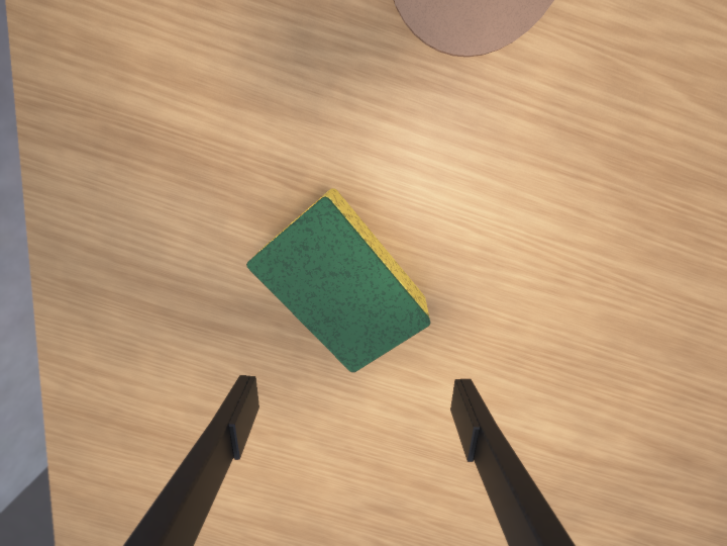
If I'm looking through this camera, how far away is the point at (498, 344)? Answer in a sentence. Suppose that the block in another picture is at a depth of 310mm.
I'd say 256mm.
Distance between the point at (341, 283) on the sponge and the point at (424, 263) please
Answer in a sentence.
It comes to 64mm.
